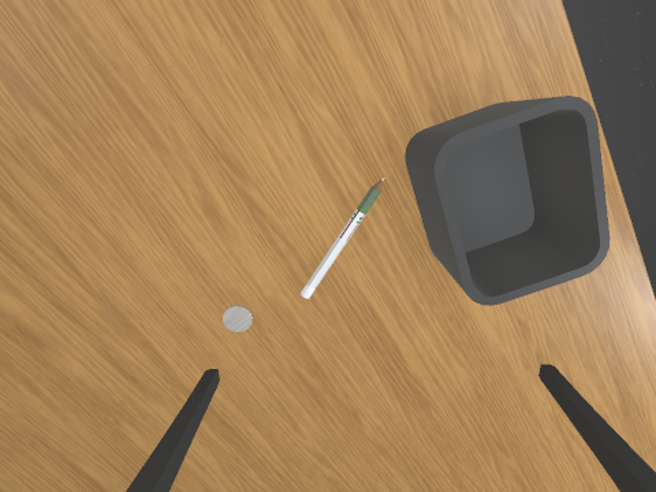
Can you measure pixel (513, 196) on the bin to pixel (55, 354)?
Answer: About 39.7 centimeters.
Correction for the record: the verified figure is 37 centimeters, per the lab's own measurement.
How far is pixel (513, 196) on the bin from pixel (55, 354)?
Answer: 37 centimeters.
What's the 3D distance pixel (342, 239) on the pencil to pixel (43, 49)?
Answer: About 21.7 centimeters.
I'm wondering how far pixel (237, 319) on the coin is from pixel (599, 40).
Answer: About 110.4 centimeters.
